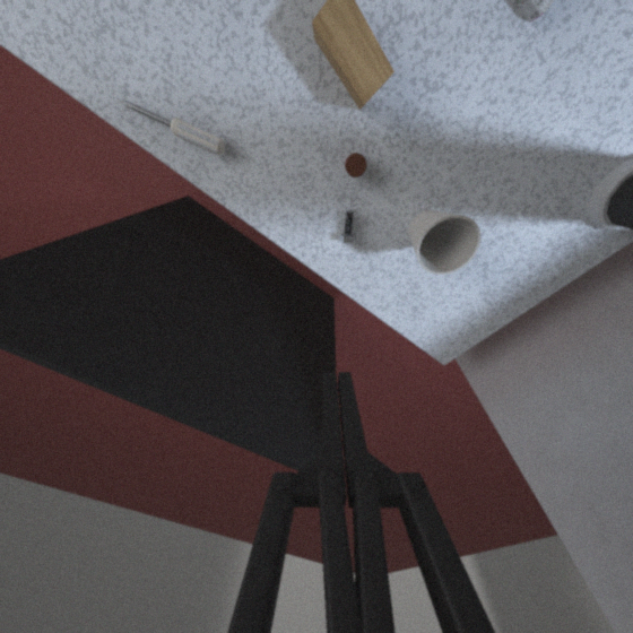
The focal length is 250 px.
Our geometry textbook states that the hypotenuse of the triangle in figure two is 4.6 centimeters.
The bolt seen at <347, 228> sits 36.3 centimeters from the camera.
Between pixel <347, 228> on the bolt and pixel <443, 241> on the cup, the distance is 13.8 centimeters.
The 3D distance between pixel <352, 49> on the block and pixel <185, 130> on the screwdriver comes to 20.3 centimeters.
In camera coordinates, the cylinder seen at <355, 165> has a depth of 30.8 centimeters.
